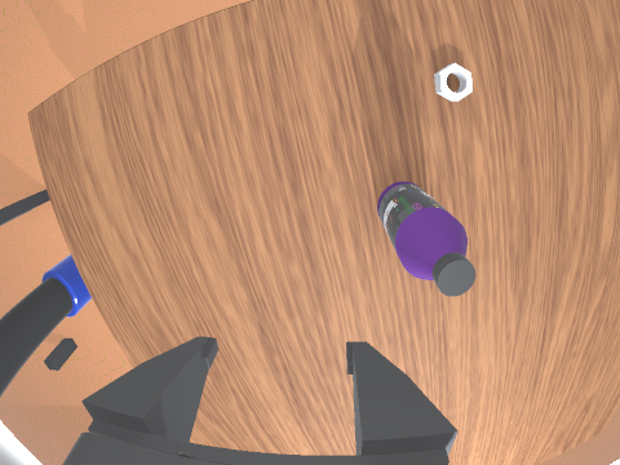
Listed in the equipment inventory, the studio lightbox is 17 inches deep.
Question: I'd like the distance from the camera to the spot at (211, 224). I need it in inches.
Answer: 15.7 inches

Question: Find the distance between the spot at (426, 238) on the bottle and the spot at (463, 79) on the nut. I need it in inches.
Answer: 8.2 inches

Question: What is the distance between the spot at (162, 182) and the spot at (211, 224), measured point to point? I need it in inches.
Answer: 3.3 inches

